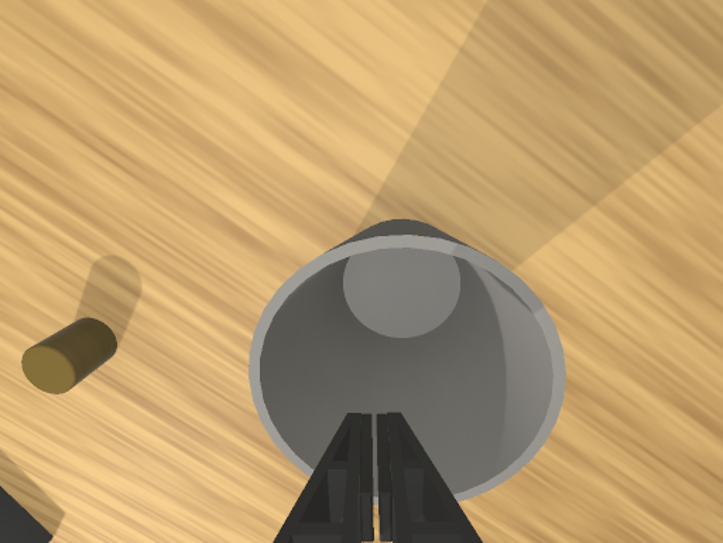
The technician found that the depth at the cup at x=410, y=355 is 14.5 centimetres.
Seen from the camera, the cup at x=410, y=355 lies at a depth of 14.5 centimetres.
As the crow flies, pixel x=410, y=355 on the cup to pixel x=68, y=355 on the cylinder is 12.3 centimetres.
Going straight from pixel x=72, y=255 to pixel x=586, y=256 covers 19.2 centimetres.
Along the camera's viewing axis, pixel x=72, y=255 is 16 centimetres out.
